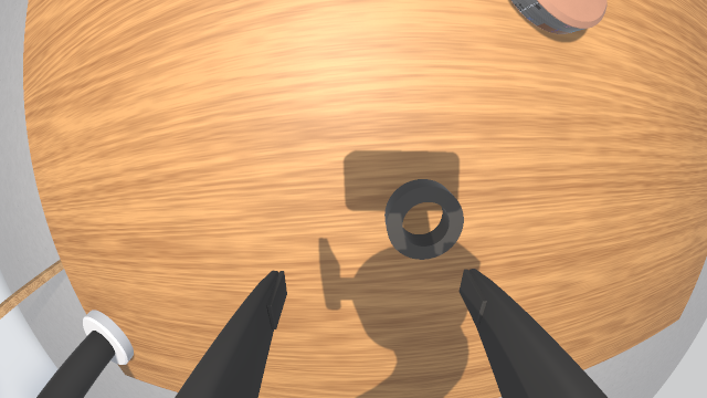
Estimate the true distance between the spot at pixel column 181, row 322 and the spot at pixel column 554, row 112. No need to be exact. 40 centimetres
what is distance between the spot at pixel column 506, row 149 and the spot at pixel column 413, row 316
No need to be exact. 16 centimetres
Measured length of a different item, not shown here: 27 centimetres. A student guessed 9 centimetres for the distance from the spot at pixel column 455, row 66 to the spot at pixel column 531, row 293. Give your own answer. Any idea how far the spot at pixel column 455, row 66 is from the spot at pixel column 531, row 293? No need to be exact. 21 centimetres
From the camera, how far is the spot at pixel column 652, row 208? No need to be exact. 19 centimetres
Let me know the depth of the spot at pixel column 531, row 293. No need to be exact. 23 centimetres
